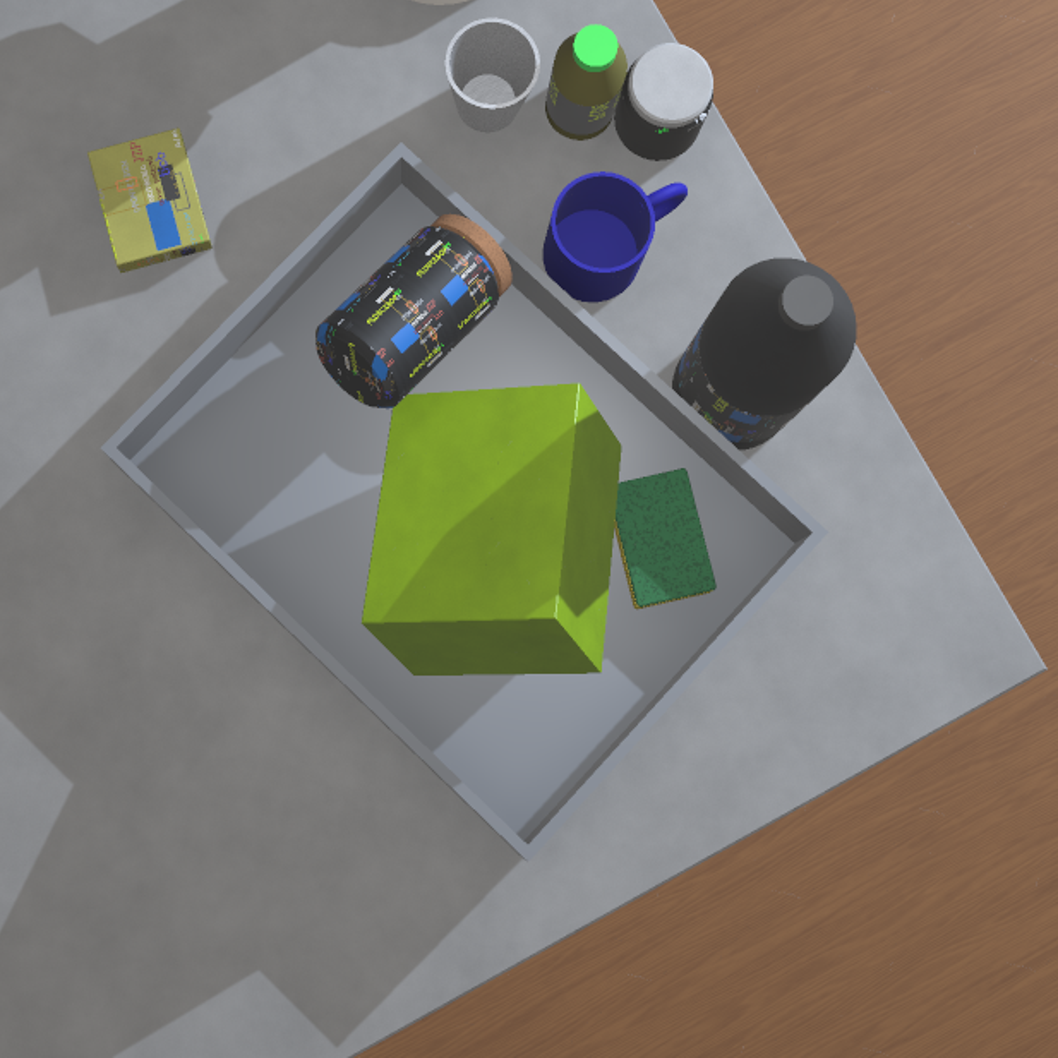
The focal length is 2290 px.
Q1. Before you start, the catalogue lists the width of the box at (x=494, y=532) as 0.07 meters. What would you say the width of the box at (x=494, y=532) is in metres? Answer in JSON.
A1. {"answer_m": 0.07}

